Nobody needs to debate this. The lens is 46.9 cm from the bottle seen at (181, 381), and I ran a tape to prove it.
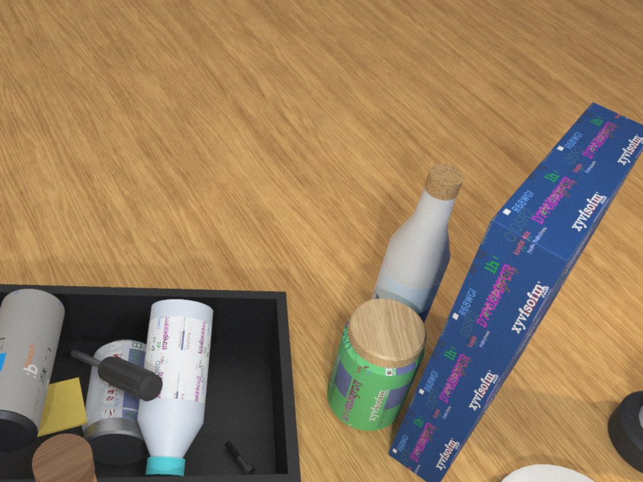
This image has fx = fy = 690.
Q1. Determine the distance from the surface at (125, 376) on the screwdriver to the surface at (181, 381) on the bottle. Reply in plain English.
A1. I get 3.7 cm.

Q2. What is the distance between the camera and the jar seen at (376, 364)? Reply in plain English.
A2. 49.8 cm from the camera.

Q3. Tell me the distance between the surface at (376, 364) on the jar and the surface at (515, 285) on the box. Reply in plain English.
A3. Straight line: 14.7 cm.

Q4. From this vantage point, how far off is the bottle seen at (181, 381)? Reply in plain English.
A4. The answer is 46.9 cm.

